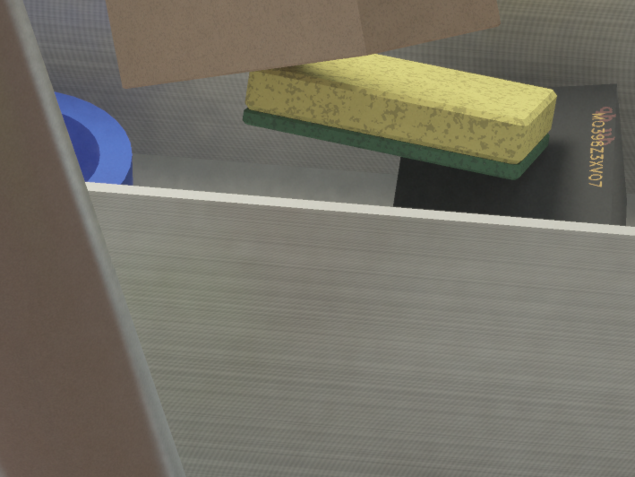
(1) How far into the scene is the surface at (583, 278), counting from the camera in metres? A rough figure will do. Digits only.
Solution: 0.91
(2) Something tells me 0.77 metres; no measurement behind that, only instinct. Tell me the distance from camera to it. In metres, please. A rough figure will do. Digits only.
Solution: 0.91
